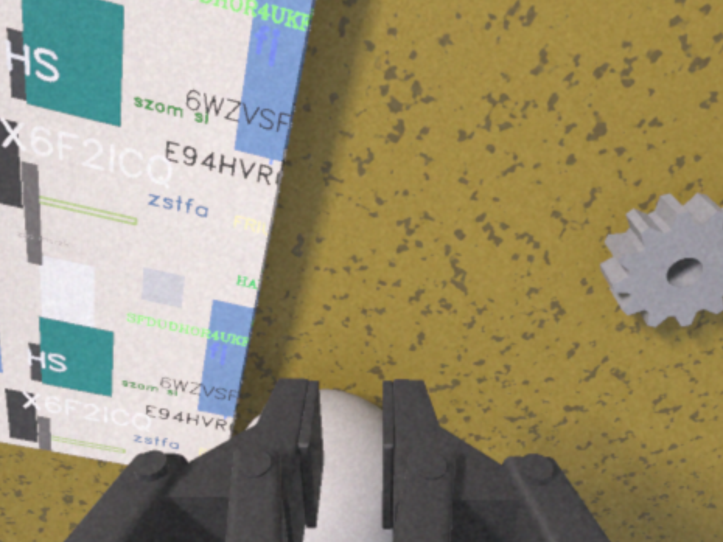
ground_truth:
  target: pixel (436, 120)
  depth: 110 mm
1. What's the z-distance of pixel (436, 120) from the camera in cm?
That's given as 11 centimeters.
